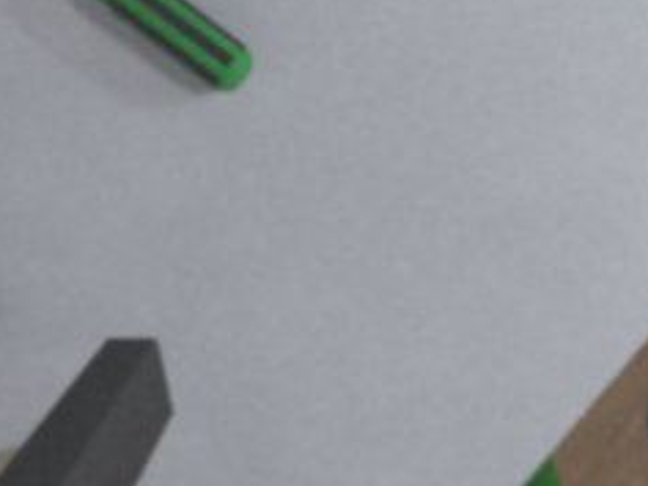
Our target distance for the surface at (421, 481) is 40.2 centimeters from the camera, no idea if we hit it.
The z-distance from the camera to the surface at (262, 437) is 34.5 centimeters.
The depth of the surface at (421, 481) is 34.2 centimeters.
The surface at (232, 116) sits 30.7 centimeters from the camera.
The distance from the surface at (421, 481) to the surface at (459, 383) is 5.2 centimeters.
